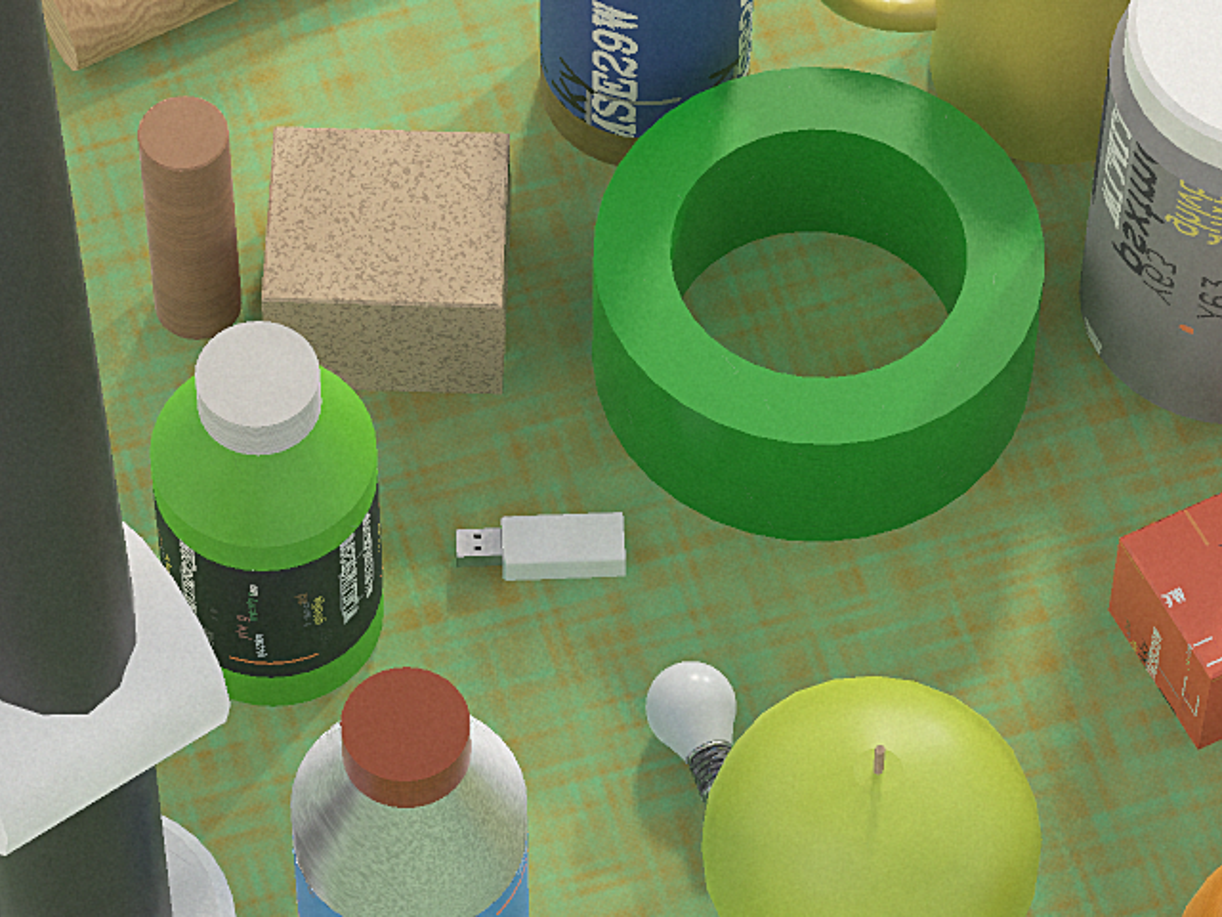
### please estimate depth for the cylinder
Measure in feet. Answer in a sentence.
Seen from the camera, the cylinder lies at a depth of 5.2 feet.

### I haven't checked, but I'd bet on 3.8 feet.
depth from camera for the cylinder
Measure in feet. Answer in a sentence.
The depth of the cylinder is 5.2 feet.

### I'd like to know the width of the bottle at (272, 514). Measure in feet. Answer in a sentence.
The physical width of the bottle at (272, 514) comes out to 0.2 feet.

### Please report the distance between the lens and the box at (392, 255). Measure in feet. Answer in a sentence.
The distance from the camera to the box at (392, 255) is 5.2 feet.

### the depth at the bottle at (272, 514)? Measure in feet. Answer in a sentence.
Along the camera's viewing axis, the bottle at (272, 514) is 4.9 feet out.

